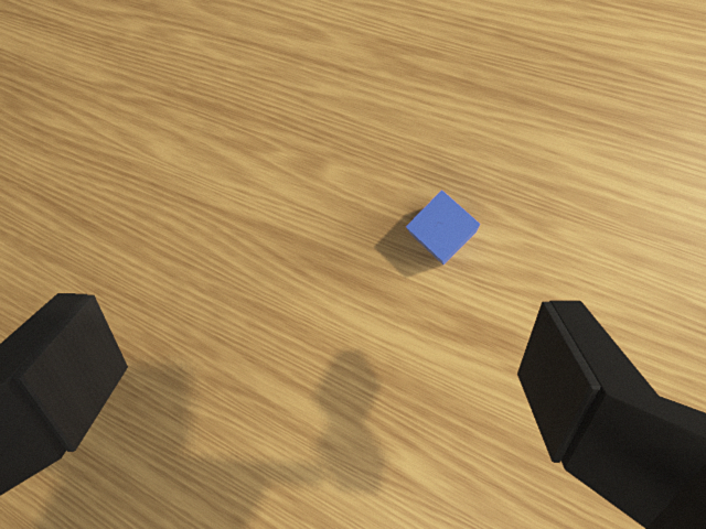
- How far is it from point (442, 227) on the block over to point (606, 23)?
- 11 cm.
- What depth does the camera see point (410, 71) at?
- 18.2 cm.
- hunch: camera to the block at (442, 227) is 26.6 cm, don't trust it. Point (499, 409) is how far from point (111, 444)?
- 18.9 cm.
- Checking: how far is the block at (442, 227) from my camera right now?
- 15.4 cm.
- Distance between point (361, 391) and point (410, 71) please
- 14.6 cm.
